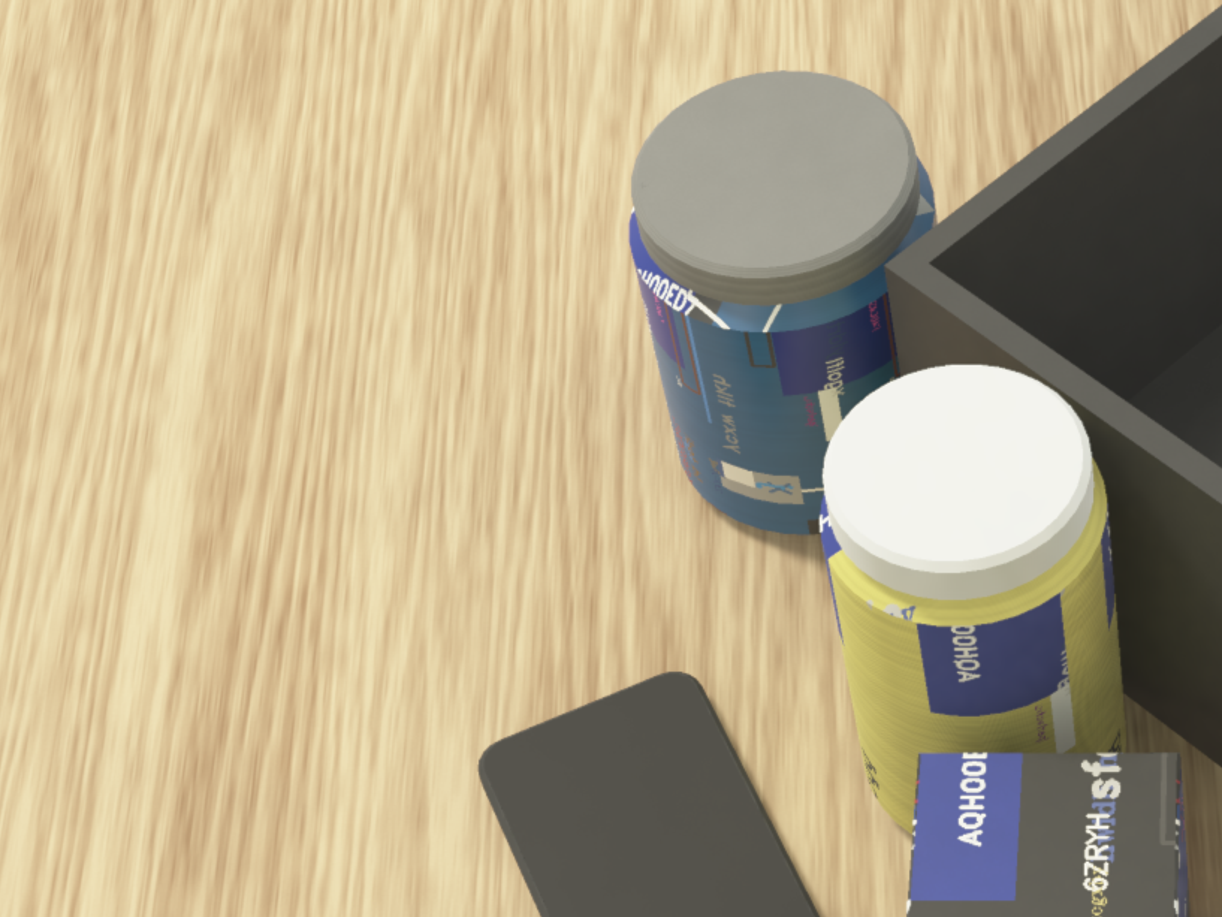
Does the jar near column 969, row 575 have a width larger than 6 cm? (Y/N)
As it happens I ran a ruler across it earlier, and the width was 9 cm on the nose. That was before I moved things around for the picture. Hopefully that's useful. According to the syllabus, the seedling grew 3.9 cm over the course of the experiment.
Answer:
Y
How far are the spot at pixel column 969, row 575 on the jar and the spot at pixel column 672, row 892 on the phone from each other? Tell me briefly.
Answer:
19 cm
